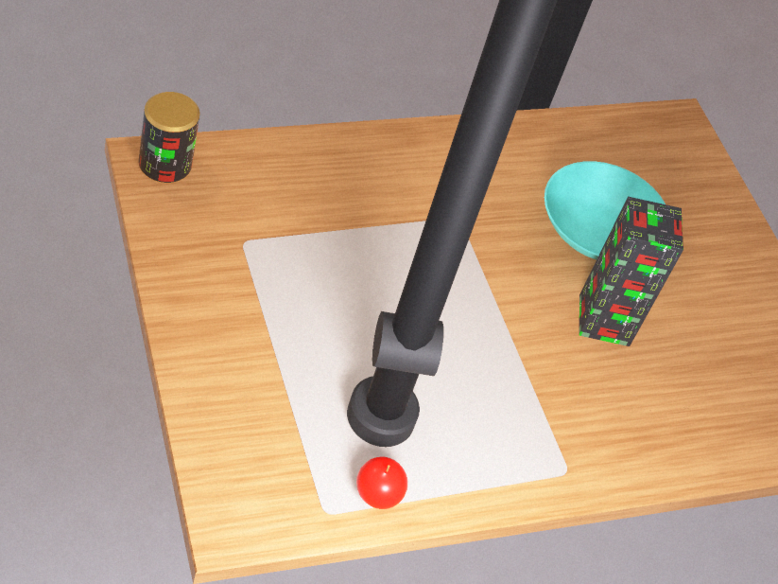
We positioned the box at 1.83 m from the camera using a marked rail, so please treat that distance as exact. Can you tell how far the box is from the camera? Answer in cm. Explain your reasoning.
Depth ≈ 183.0 cm, as given
So the depth is 183.0 cm.
